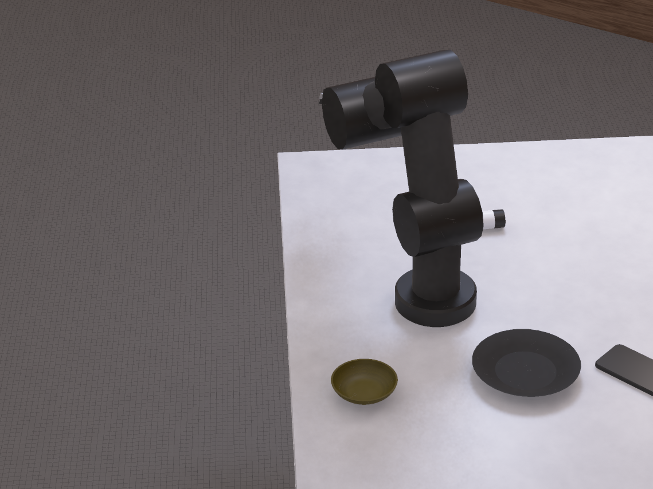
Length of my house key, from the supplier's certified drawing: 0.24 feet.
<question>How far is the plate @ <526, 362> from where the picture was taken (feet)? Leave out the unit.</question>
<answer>7.9</answer>
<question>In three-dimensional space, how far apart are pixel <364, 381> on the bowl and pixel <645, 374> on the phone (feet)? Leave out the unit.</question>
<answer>1.4</answer>
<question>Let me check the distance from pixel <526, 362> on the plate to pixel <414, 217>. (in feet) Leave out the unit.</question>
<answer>1</answer>
